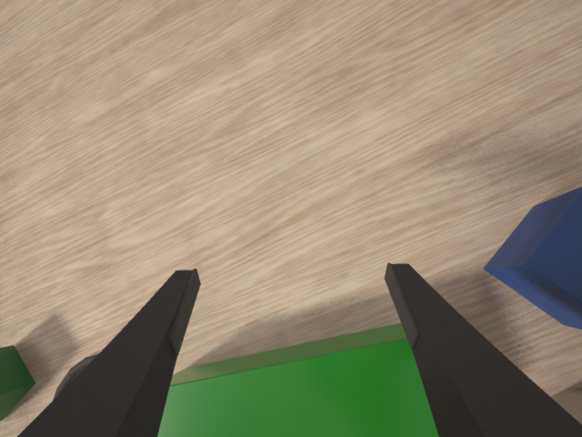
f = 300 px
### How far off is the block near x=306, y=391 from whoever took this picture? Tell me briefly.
15.4 centimetres, roughly.

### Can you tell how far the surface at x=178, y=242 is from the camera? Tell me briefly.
Estimated at 23.9 centimetres.

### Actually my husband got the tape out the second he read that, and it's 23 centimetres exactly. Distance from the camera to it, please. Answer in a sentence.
The camera is 23 centimetres from the surface at x=178, y=242.

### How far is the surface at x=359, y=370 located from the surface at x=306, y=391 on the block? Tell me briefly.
2.9 centimetres

